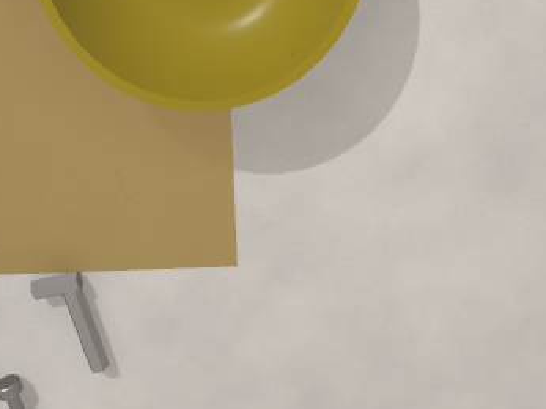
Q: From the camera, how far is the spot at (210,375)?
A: Around 254 millimeters.
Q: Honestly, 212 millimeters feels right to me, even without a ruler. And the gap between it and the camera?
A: Around 254 millimeters.
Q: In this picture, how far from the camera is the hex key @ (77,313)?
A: Around 233 millimeters.
